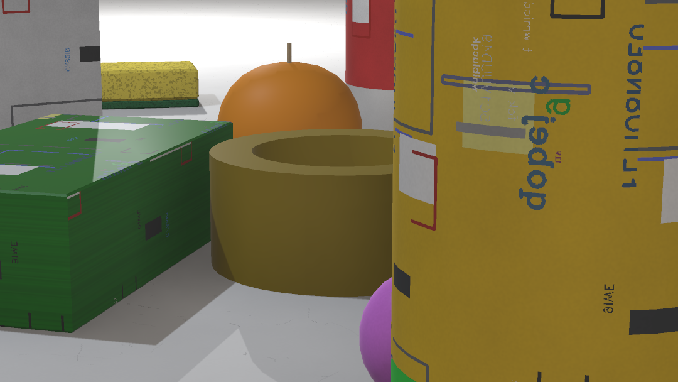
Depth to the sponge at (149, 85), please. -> About 100.5 cm.
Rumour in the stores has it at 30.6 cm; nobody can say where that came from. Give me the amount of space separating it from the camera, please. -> About 100.5 cm.
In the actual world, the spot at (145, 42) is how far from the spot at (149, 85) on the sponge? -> About 52.8 cm.
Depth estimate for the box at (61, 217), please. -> About 46.2 cm.
